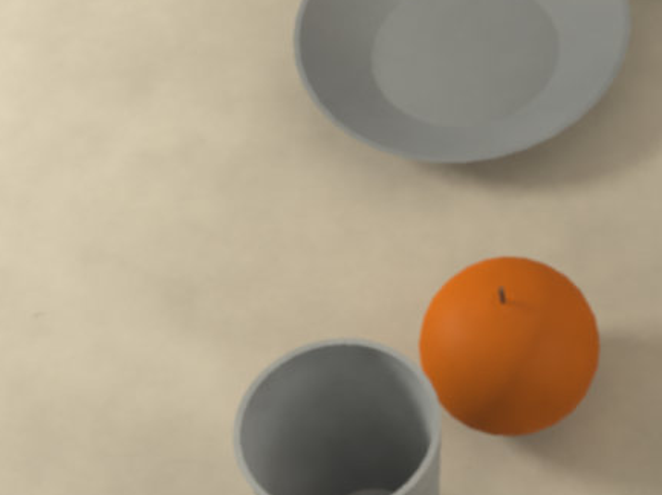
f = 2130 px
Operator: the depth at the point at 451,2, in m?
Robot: 1.12 m
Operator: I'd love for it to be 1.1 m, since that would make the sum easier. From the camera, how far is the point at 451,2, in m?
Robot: 1.12 m
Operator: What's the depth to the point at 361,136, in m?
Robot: 1.05 m
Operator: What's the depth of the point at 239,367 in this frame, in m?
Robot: 1.02 m
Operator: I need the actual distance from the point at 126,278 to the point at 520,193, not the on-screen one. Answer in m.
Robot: 0.2 m
